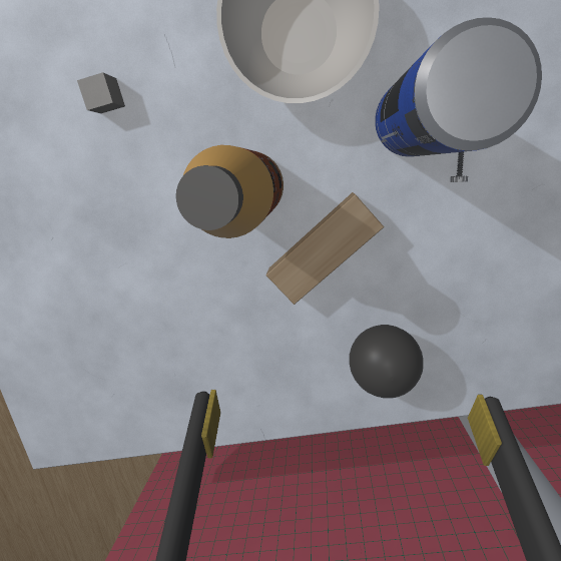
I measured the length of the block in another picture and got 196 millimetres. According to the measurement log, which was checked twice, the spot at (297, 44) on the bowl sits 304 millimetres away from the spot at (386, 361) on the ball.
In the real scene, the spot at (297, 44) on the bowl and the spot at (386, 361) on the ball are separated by 304 millimetres, point to point.
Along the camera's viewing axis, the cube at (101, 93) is 385 millimetres out.
